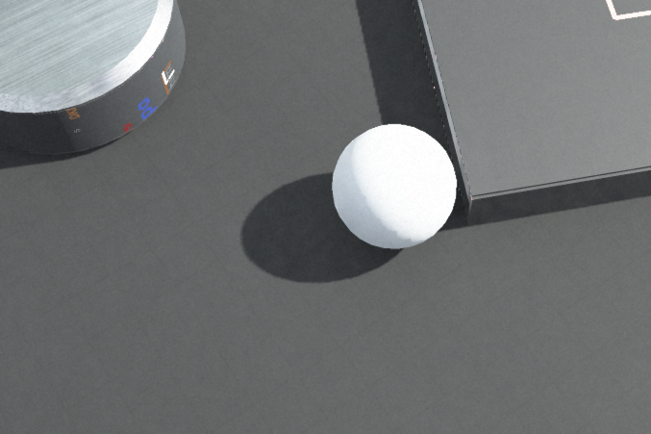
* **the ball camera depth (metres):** 0.316
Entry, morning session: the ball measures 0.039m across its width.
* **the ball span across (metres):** 0.039
